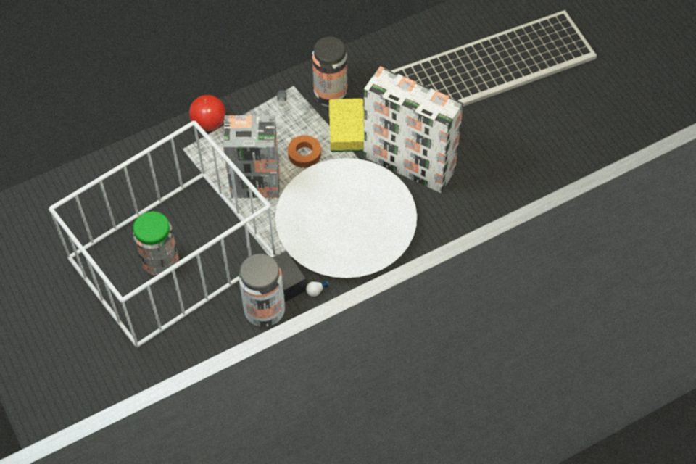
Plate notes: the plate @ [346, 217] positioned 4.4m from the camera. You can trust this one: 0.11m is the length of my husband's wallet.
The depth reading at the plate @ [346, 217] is 4.4m.
